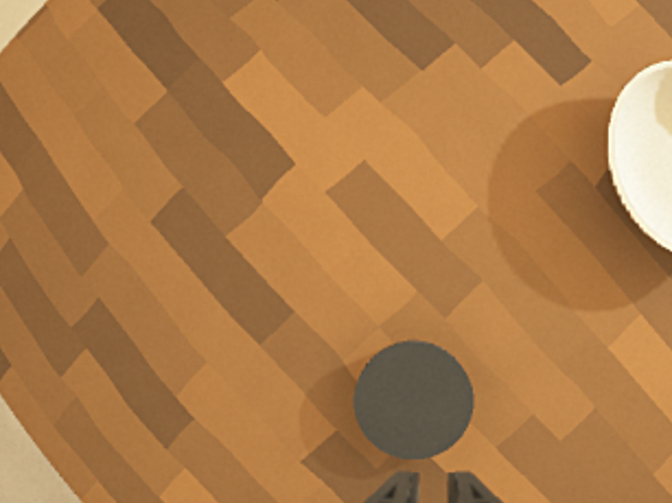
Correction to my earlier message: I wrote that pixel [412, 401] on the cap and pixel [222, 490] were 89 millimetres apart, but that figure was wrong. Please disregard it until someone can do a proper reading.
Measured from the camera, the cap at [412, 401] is 232 millimetres away.
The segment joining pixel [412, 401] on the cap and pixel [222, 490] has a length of 108 millimetres.
